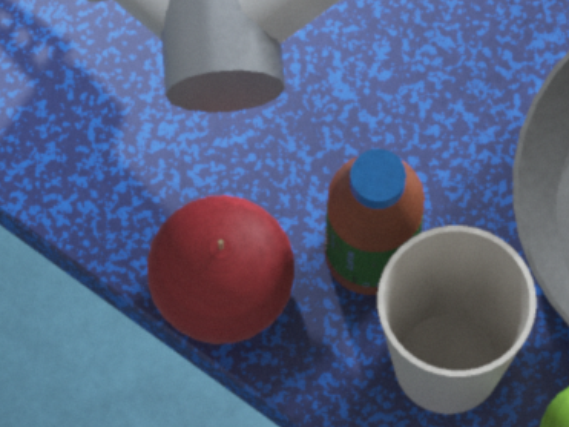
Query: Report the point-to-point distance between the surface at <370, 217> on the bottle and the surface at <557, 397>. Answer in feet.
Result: 0.5
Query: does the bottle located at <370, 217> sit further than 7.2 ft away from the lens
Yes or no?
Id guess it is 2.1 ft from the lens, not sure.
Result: yes
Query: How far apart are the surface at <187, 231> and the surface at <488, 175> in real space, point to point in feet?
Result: 0.6
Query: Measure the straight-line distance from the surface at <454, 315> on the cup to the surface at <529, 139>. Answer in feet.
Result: 0.4
